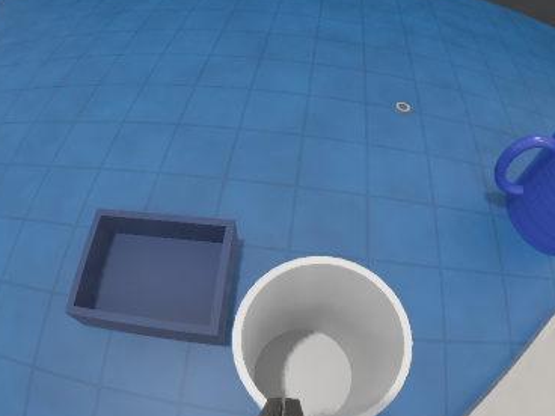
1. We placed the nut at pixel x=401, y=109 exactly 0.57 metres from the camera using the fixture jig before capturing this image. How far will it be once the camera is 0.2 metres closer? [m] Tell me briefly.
Going by the figure you gave, it's 0.37 metres.
